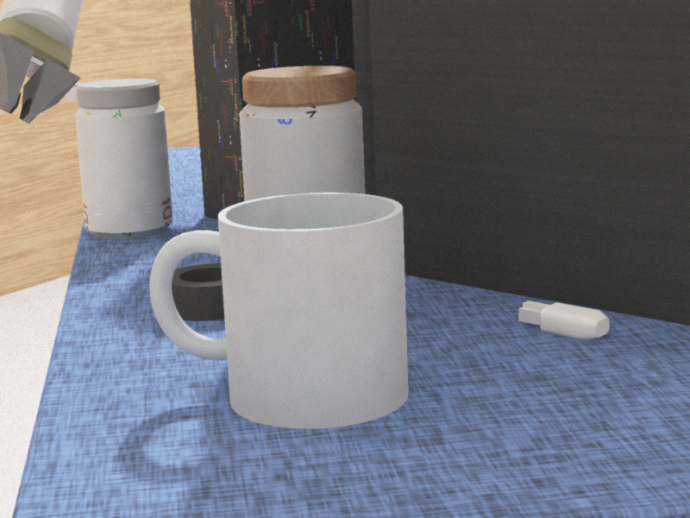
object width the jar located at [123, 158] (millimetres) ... 60
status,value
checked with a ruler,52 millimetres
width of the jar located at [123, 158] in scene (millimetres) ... 52
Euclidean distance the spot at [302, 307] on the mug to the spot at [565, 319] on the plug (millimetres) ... 147
